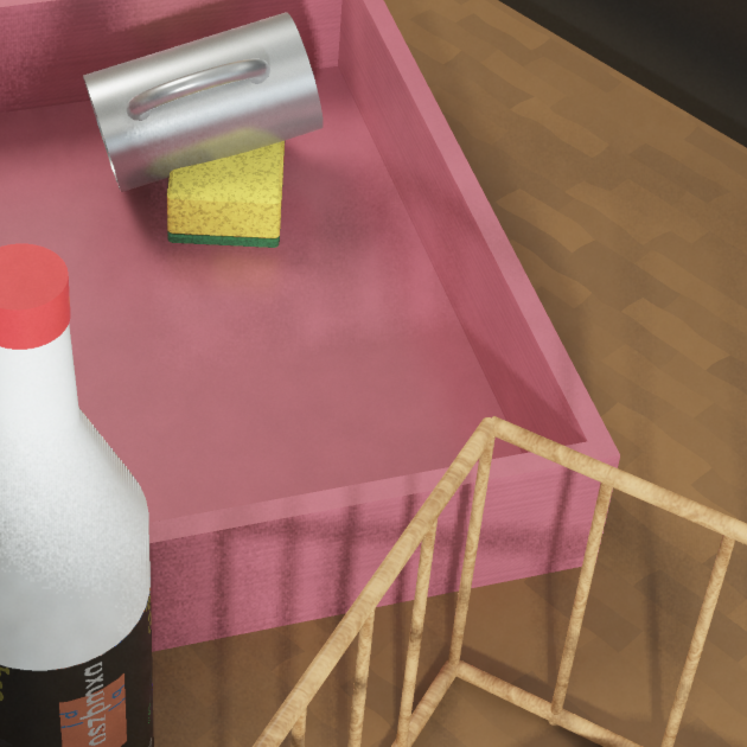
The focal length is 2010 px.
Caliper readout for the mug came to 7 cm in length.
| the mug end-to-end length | 7 cm |
